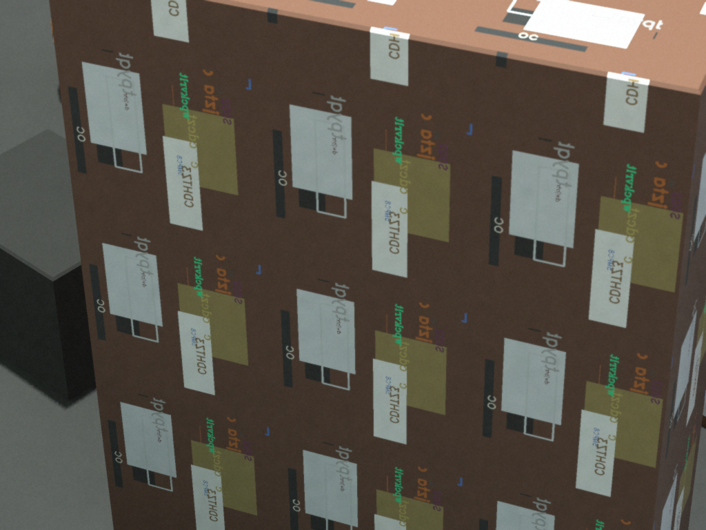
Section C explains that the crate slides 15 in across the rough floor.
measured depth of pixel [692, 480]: 22.2 in.
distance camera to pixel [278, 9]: 17.9 in.
